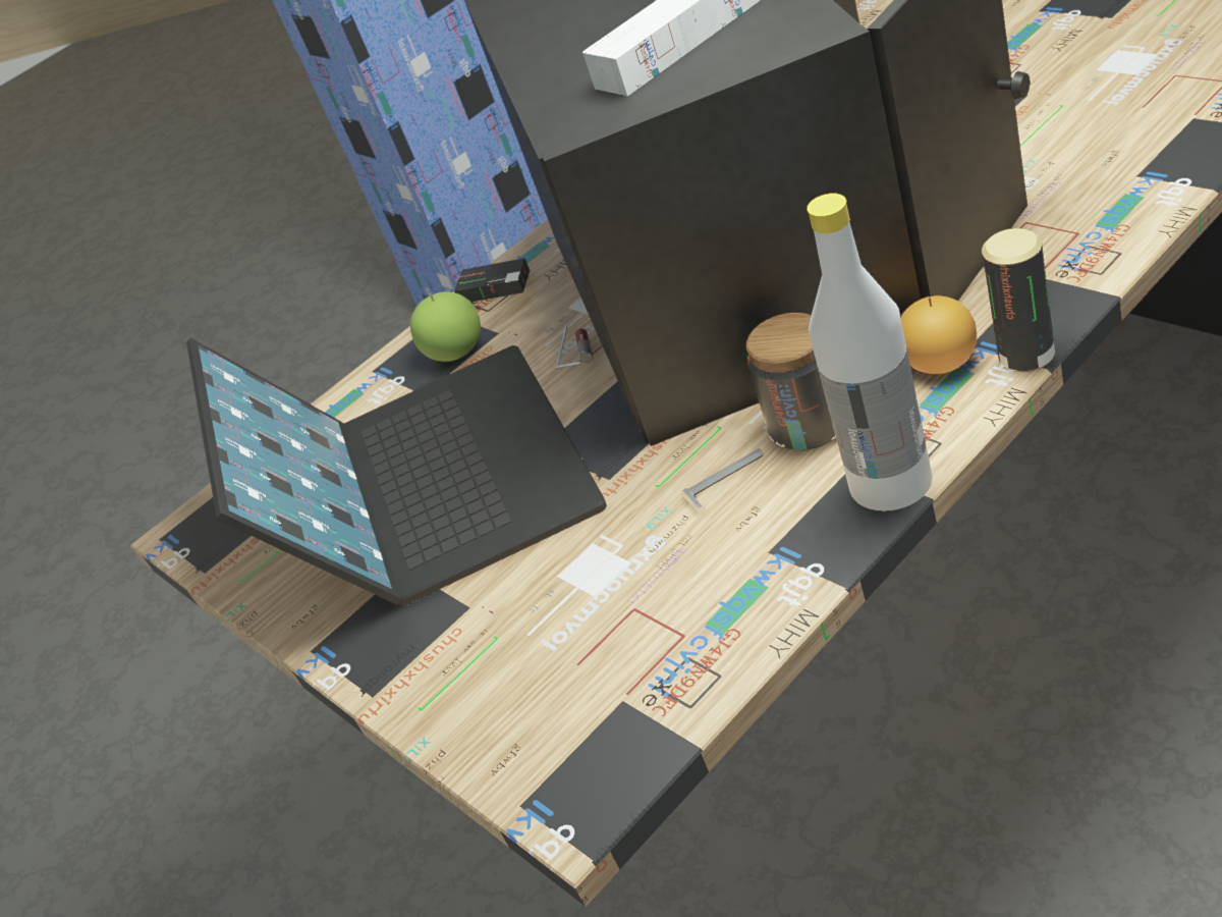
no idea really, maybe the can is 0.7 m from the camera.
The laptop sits 1.5 m from the camera.
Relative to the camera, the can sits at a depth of 1.3 m.
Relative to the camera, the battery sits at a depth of 1.6 m.
